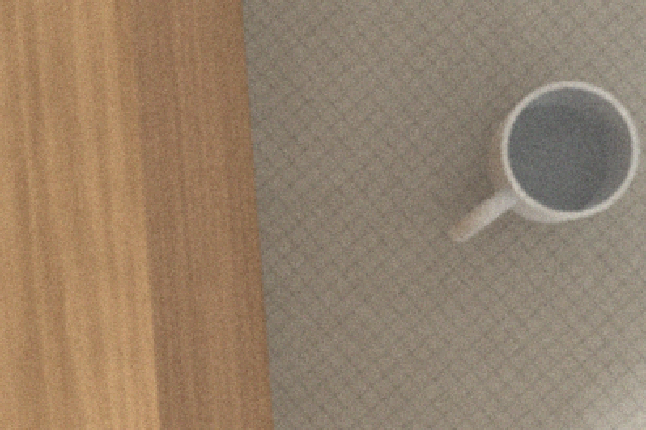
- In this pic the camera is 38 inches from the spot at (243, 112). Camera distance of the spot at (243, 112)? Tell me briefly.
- Depth: 38 inches.
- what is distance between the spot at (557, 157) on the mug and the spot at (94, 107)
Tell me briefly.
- I get 22.5 inches.
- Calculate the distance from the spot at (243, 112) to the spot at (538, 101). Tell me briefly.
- I get 6.1 inches.
